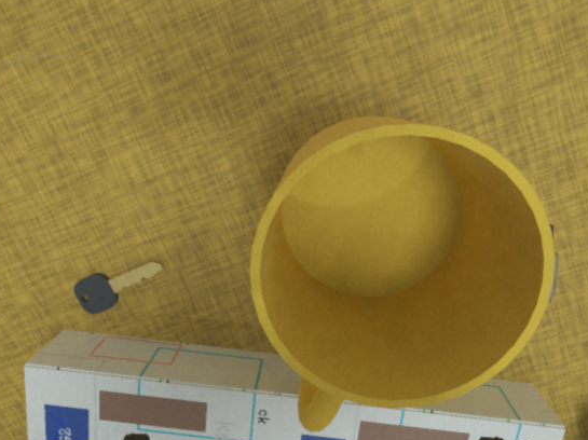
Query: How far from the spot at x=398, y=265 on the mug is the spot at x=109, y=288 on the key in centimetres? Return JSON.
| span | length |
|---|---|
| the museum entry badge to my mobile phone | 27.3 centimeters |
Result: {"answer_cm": 14.6}
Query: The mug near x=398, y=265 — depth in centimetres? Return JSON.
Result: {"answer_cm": 22.7}
